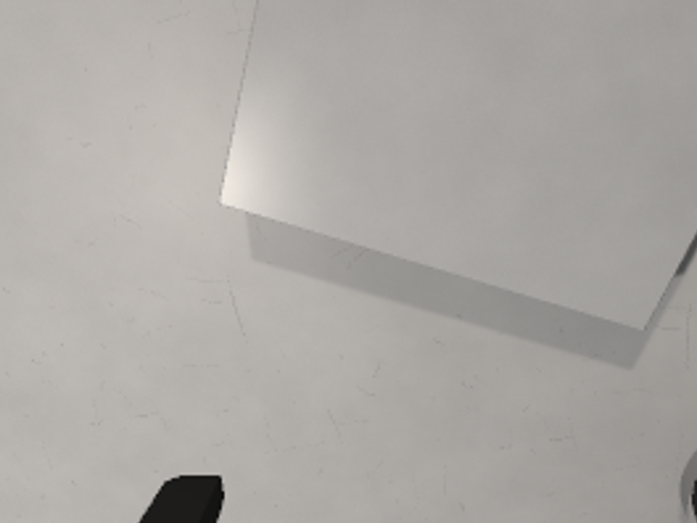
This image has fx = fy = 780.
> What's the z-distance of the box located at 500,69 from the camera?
275mm
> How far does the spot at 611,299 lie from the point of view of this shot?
309mm
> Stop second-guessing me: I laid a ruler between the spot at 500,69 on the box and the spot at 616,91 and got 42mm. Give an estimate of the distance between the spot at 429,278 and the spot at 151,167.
129mm
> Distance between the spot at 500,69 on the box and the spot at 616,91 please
42mm
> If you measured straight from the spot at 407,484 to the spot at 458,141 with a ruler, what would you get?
207mm
